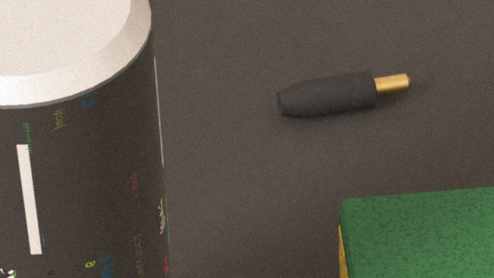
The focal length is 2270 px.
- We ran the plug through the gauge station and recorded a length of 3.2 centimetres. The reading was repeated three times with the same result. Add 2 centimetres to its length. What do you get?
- 5.2 centimetres.
